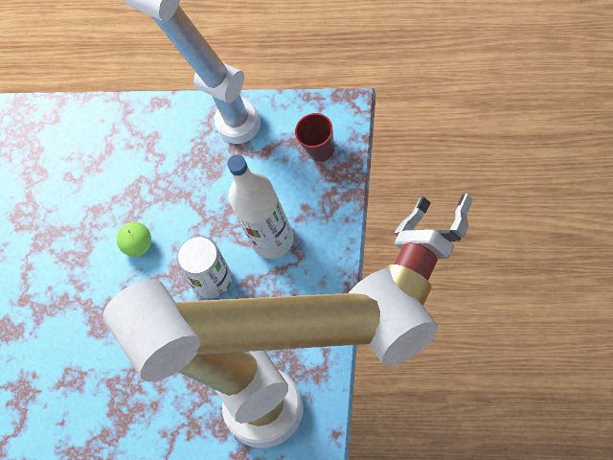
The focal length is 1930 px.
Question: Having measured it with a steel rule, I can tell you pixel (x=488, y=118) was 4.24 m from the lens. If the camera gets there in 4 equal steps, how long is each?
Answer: That comes to 1.06 m.

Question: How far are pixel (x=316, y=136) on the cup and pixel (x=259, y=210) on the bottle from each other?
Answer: 0.29 m

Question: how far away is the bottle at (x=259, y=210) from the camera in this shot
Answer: That's 3.19 m.

